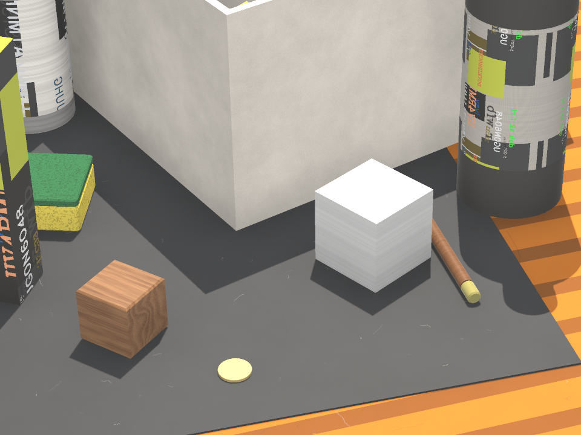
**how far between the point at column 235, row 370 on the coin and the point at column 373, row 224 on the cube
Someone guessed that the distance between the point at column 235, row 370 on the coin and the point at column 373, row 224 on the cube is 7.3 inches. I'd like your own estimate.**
5.2 inches

